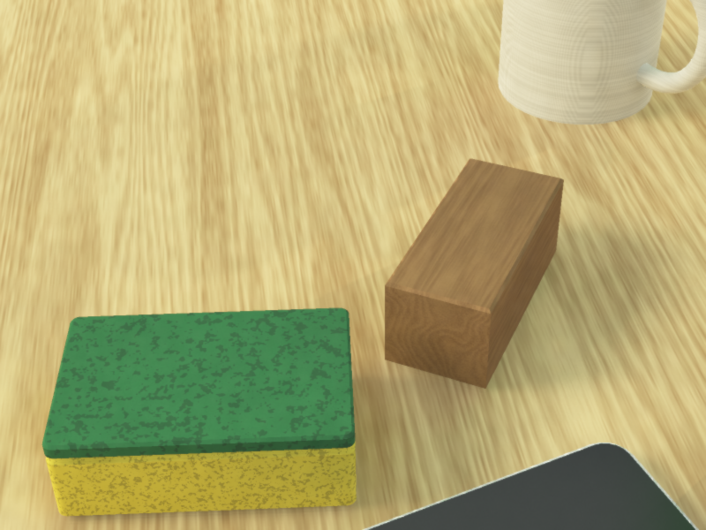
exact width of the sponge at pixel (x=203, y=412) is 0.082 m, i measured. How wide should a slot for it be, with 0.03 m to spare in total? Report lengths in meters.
0.112 m
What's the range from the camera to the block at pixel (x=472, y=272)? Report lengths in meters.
approximately 0.361 m
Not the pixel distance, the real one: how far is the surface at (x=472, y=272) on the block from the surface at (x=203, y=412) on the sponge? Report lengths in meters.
approximately 0.094 m
